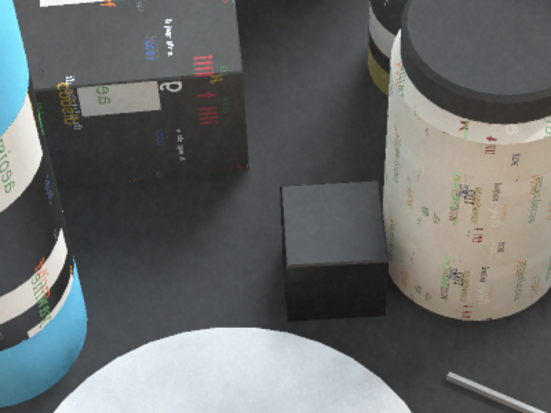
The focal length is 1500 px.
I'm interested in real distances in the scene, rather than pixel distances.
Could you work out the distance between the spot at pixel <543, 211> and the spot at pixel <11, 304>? roughly 20 centimetres
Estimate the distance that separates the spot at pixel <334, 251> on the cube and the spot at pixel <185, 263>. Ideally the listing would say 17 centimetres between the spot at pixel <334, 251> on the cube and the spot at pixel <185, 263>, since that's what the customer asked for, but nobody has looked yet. roughly 8 centimetres
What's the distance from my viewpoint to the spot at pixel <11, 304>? roughly 55 centimetres
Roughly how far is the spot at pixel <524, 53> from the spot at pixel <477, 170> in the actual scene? roughly 4 centimetres
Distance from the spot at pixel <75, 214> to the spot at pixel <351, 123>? roughly 13 centimetres
